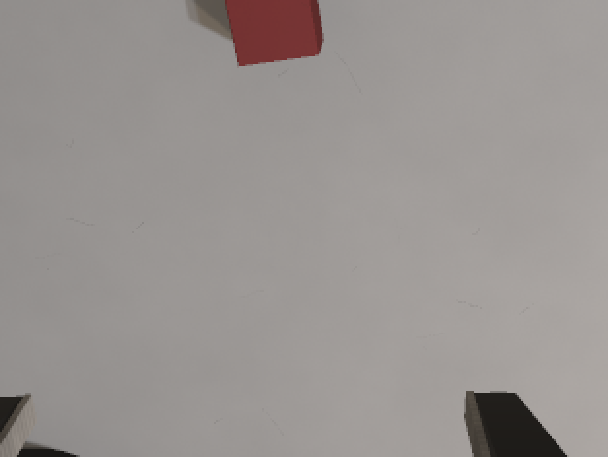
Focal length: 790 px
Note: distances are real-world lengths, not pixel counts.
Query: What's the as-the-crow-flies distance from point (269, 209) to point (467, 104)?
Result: Estimated: 9 centimetres.
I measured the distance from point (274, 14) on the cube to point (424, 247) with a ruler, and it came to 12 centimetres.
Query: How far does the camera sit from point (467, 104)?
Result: 31 centimetres from the camera.
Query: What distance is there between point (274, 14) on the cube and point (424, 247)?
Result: The stated value is 12 centimetres.
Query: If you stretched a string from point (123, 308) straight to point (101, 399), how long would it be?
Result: It comes to 5 centimetres.
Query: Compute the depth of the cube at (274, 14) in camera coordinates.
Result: The depth is 27 centimetres.
